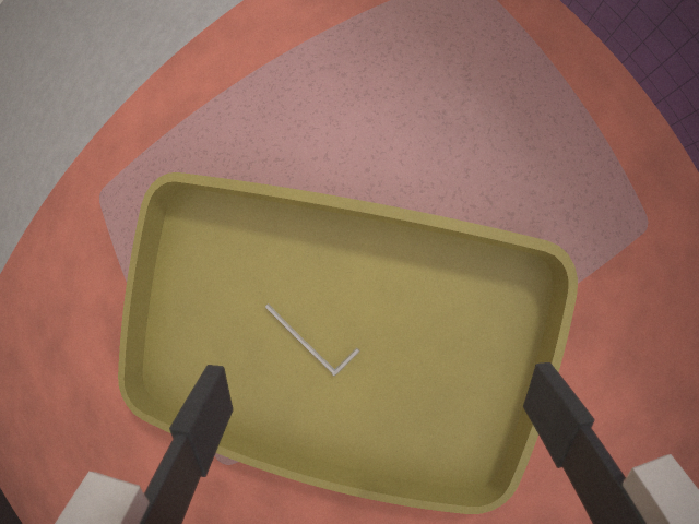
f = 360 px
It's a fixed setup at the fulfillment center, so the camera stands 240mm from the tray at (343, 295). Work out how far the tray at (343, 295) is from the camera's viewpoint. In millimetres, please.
240mm
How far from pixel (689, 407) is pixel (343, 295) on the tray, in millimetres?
approximately 330mm
